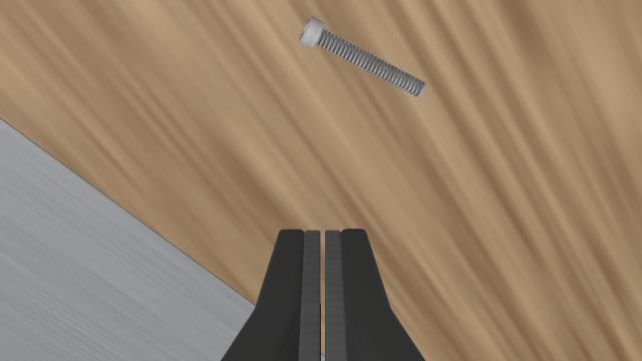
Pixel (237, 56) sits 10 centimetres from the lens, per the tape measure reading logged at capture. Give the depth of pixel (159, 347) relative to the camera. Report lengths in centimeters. around 12.7 cm
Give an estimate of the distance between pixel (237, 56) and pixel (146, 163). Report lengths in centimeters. around 2.6 cm
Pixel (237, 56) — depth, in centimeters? 10 cm
